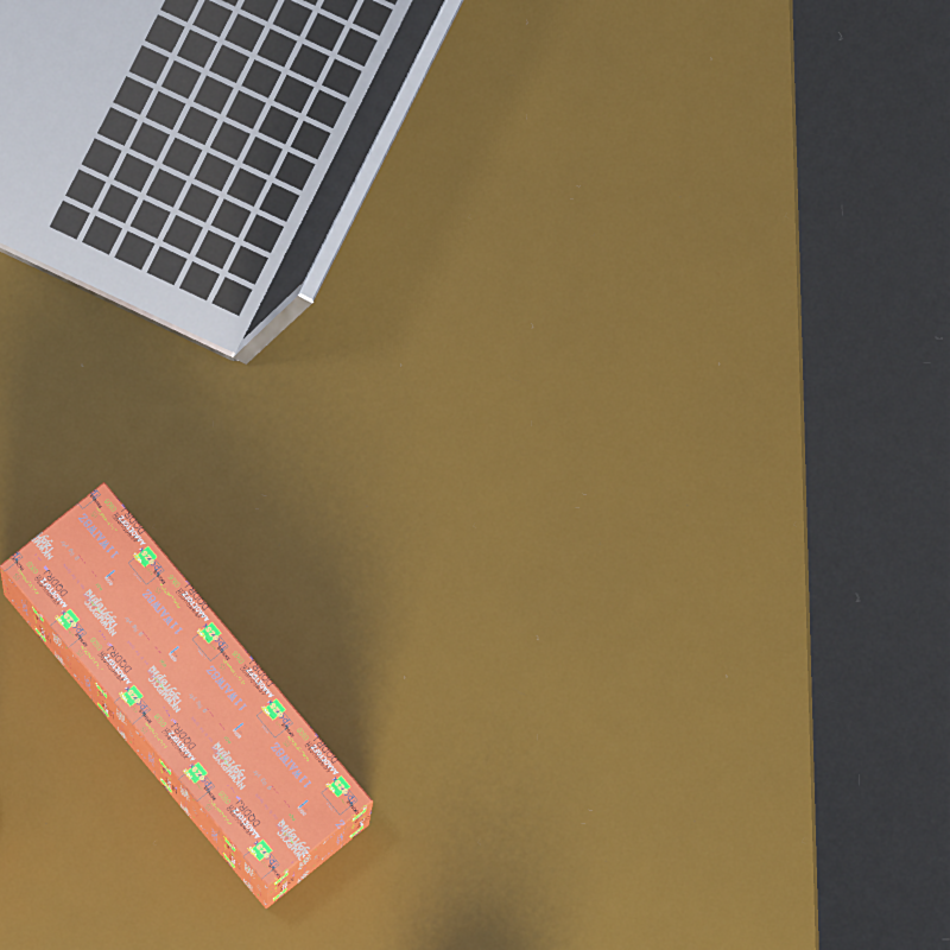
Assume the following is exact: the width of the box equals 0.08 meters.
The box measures 0.08 meters across.
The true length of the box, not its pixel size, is 0.22 meters.
